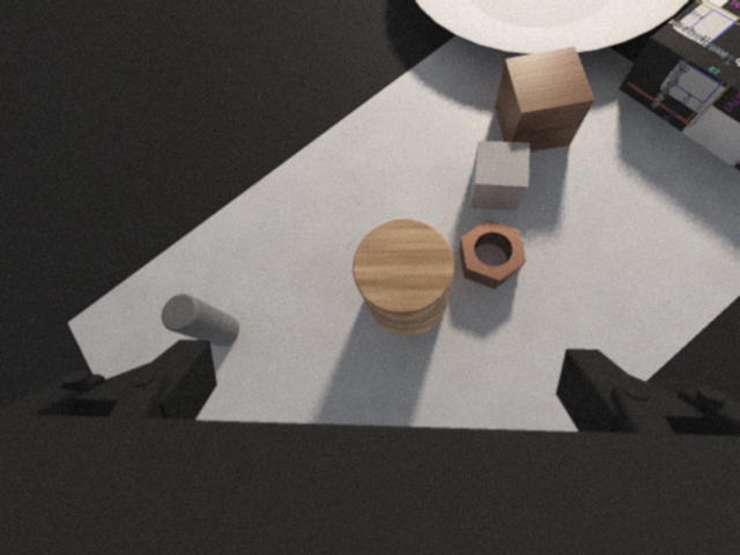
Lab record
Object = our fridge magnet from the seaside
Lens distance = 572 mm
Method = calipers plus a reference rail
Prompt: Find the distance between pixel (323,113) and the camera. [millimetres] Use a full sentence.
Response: The distance between the lens and pixel (323,113) is 288 mm.

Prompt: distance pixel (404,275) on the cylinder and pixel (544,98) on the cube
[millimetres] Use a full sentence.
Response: As the crow flies, pixel (404,275) on the cylinder to pixel (544,98) on the cube is 133 mm.

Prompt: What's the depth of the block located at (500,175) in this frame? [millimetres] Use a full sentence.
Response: The distance between the lens and the block located at (500,175) is 222 mm.

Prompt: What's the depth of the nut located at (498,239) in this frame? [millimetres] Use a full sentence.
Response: The nut located at (498,239) sits 231 mm from the camera.

